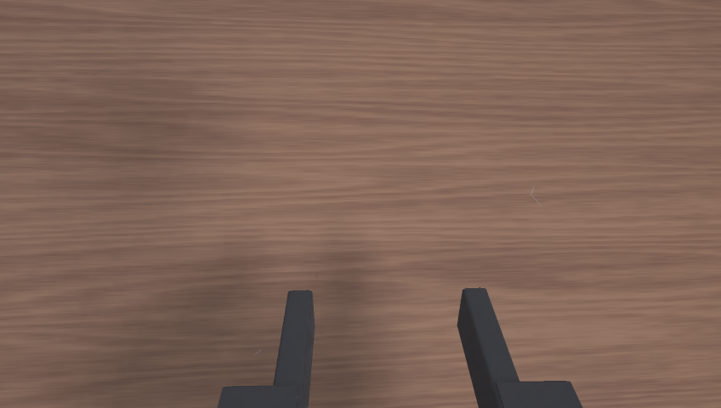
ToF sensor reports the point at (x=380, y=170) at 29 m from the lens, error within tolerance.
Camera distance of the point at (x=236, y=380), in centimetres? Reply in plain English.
The camera is 24.1 cm from the point at (x=236, y=380).
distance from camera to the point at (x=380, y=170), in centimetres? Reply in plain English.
29 m can't be right. It looks like about 28.7 cm.
